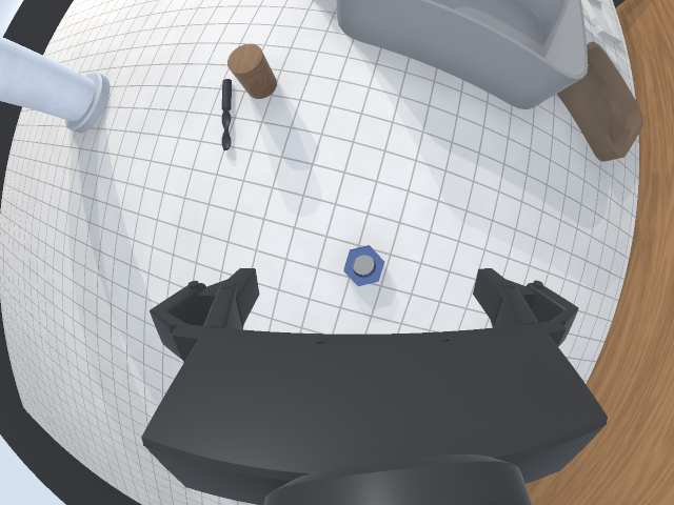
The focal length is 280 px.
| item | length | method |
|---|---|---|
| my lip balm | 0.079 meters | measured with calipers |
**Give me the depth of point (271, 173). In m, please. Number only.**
0.258

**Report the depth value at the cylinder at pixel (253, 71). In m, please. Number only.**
0.198

